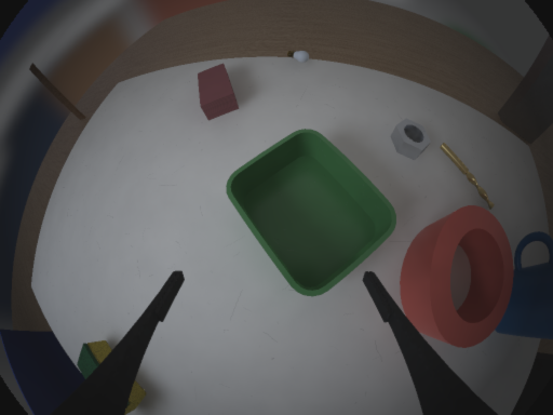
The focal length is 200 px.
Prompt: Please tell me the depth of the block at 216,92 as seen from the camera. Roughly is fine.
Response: approximately 22 cm

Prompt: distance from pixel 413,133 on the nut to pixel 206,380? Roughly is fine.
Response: approximately 34 cm

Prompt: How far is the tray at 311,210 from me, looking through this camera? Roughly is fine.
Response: approximately 17 cm

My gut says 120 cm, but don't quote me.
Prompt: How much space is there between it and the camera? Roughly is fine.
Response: approximately 17 cm

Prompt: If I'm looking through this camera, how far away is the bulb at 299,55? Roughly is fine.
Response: approximately 24 cm

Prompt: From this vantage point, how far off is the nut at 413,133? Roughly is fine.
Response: approximately 18 cm

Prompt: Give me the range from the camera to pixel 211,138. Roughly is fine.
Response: approximately 22 cm

